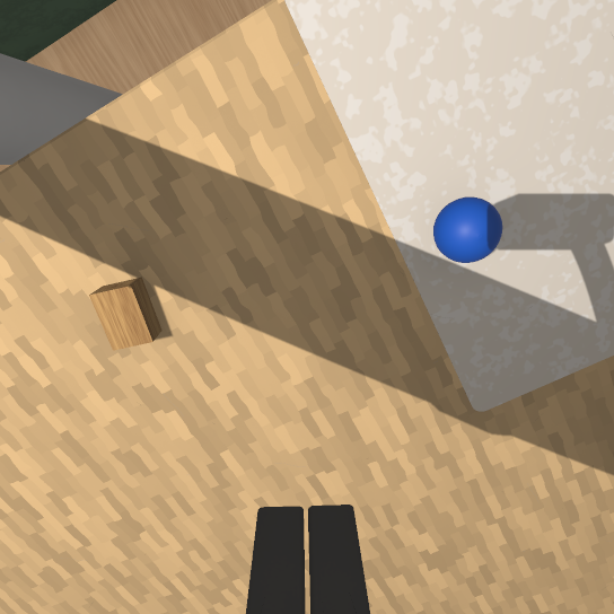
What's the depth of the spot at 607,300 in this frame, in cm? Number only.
29.5
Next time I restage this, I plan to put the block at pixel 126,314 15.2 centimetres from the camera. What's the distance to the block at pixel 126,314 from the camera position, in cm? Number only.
27.3
